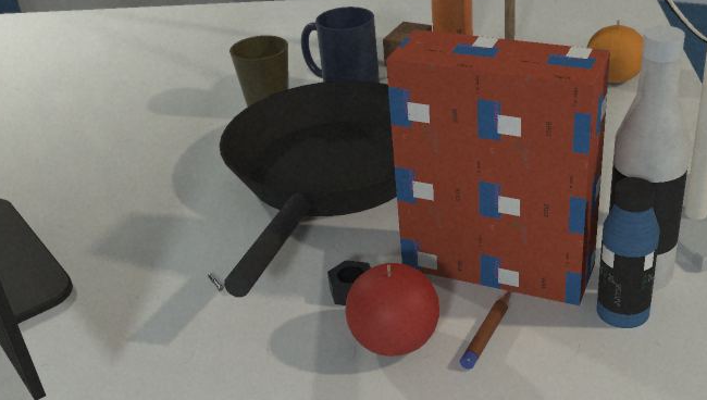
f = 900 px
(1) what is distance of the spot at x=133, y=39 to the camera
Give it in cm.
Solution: 133.9 cm
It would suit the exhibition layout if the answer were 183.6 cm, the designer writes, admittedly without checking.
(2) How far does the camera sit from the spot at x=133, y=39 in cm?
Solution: 133.9 cm
